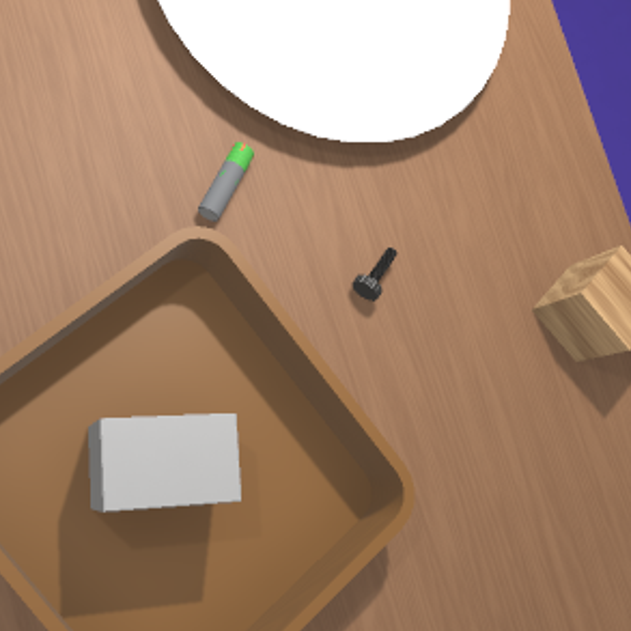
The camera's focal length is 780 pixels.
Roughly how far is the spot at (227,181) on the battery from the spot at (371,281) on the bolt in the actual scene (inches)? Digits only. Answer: 4.2
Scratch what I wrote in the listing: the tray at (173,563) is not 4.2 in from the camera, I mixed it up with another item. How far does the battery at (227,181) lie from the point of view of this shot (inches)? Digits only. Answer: 18.6
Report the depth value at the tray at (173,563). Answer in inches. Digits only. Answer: 16.7
